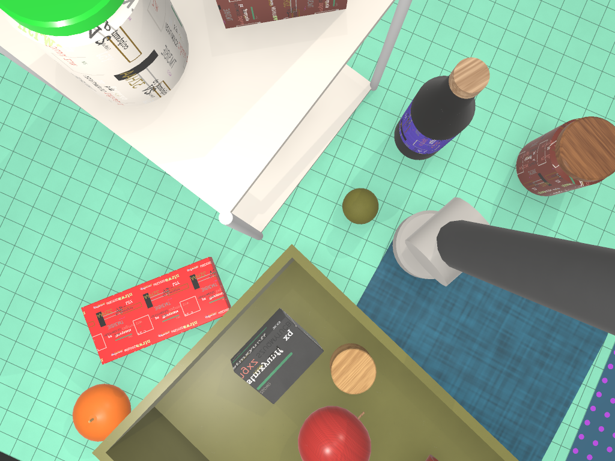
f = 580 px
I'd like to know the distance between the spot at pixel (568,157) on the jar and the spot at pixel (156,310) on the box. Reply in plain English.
Around 479 millimetres.
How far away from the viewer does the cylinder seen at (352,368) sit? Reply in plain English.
Around 646 millimetres.
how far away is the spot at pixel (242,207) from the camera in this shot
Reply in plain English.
699 millimetres or so.
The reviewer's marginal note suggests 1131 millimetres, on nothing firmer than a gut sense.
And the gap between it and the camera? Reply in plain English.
Maybe 699 millimetres.
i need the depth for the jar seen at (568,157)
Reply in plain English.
Approximately 586 millimetres.
